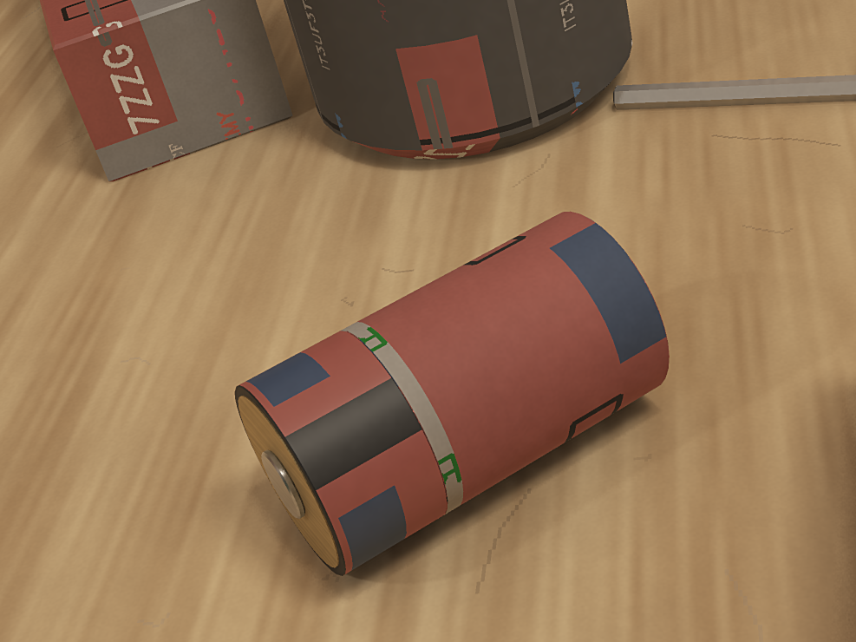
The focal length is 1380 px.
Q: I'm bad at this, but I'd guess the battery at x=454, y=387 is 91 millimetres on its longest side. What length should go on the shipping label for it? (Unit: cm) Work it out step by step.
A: Depth ≈ 21.0 cm
Edges: (274, 490), (641, 275)
Size in pixels = √((641 − 274)² + (490 − 275)²) = 425 px
Actual size = depth × size in pixels / focal length = 21.0 × 425 / 1380 = 6.5 cm
